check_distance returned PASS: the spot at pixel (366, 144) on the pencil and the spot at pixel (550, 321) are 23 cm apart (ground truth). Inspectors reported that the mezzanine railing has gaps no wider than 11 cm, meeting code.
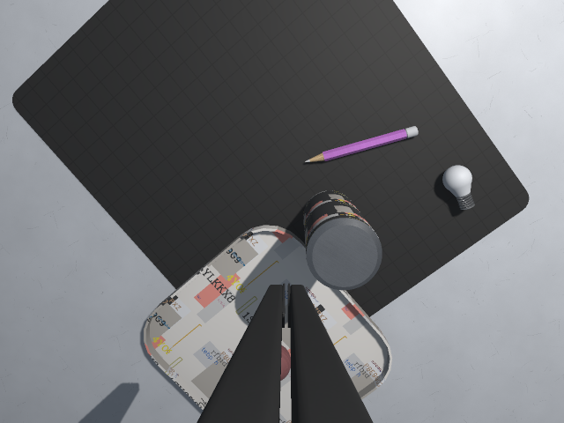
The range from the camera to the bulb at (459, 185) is 31 cm.
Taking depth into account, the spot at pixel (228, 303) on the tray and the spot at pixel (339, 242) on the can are 17 cm apart.
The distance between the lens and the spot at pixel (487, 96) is 32 cm.
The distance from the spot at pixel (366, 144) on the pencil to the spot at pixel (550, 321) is 23 cm.
